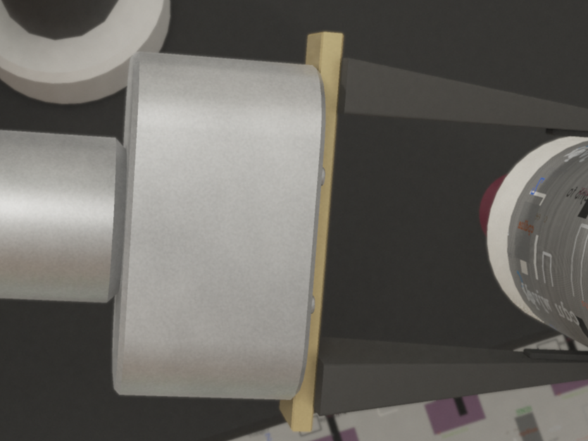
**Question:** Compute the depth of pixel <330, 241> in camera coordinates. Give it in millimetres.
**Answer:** About 612 mm from the camera.

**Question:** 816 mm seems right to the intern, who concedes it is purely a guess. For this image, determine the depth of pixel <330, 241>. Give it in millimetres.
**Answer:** Looks like 612 mm.

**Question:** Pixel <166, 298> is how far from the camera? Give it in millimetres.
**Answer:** Maybe 304 mm.

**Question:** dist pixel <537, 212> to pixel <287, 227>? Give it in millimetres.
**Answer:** I get 82 mm.

